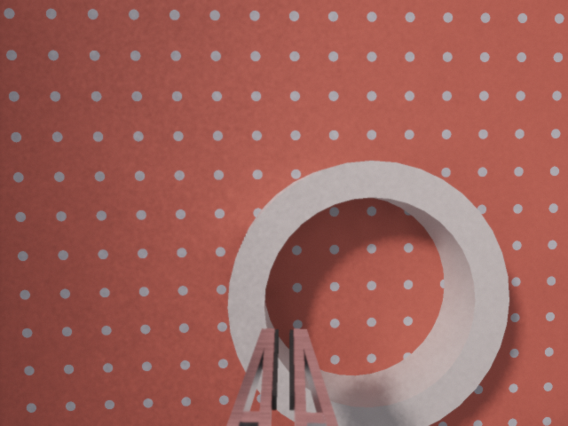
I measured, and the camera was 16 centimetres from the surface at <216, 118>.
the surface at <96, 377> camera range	16.4 centimetres
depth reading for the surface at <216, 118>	16 centimetres
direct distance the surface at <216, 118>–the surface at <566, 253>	16.3 centimetres
